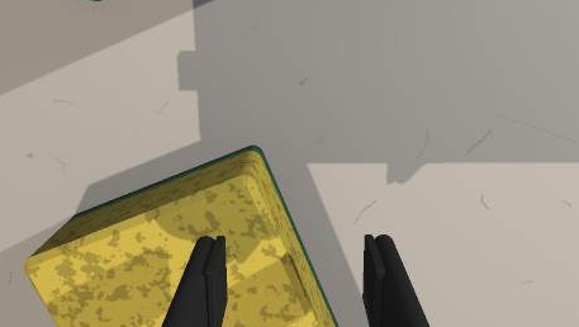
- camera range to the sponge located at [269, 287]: 0.147 m.
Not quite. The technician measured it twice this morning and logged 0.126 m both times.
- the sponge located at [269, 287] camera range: 0.126 m.
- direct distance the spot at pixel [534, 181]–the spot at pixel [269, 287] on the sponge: 0.08 m.
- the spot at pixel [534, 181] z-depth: 0.149 m.
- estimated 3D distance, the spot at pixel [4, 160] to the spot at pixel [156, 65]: 0.05 m.
